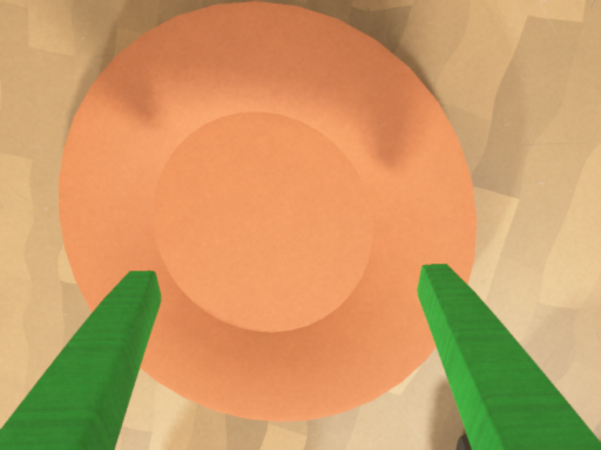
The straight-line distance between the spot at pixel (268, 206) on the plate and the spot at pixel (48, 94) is 105 mm.
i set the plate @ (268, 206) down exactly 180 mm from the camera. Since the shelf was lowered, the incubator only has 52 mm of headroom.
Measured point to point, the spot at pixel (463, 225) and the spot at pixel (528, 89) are 53 mm apart.
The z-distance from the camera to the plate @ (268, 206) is 180 mm.
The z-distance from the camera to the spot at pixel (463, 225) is 156 mm.
